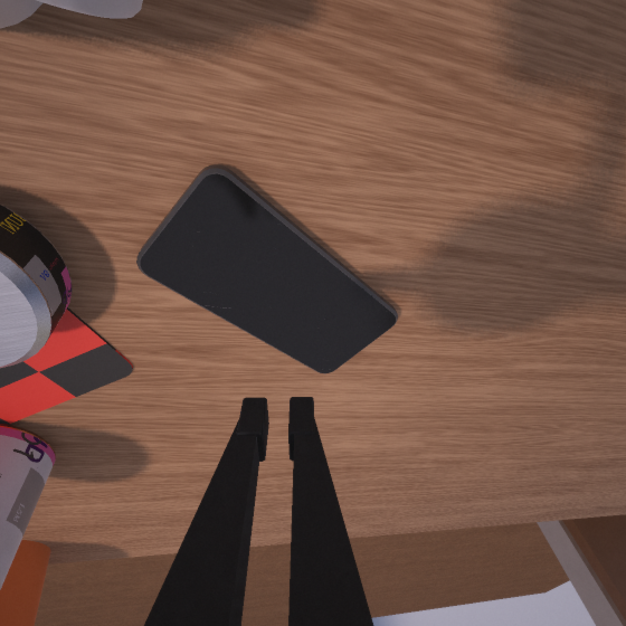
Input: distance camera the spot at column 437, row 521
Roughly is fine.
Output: 51 cm.
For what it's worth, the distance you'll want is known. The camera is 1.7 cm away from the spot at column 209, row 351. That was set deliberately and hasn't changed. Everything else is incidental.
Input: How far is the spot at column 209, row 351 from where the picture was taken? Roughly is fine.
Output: 1.7 cm can't be right. It looks like about 24 cm.
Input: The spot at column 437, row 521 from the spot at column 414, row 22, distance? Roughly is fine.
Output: 57 cm.
